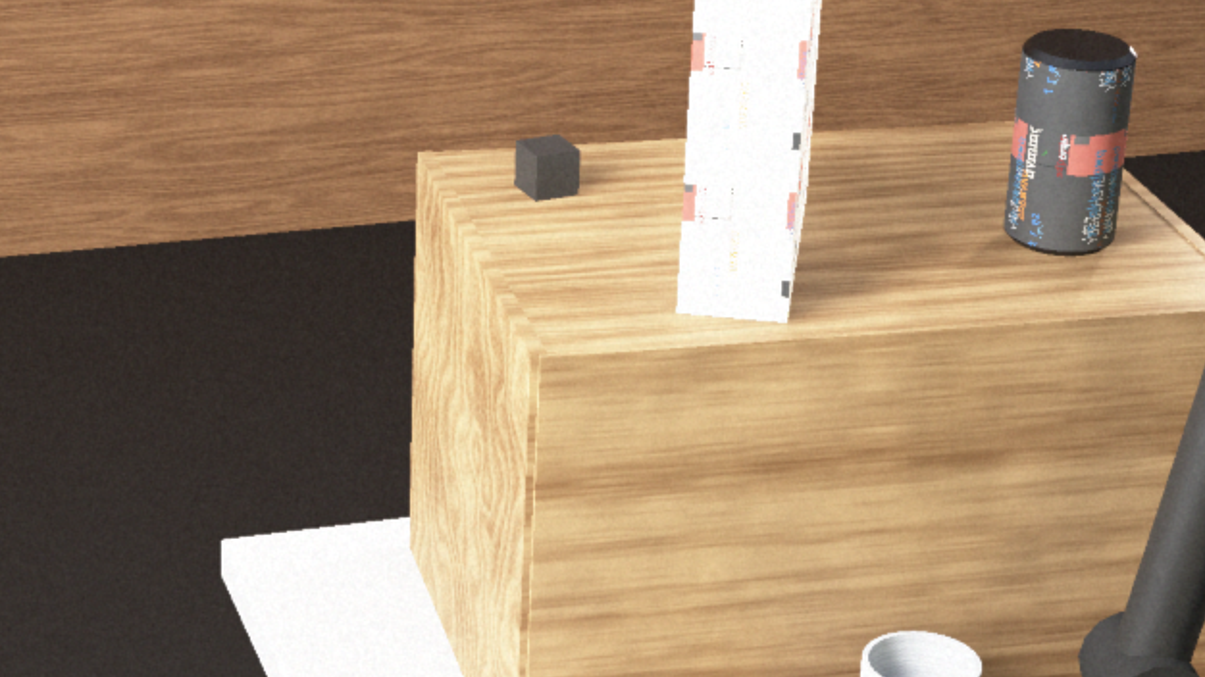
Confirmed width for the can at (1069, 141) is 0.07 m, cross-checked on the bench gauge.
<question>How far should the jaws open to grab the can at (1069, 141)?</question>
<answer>Using the given value, 0.07 m.</answer>
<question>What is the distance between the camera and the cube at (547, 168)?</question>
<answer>That's 1.94 m.</answer>
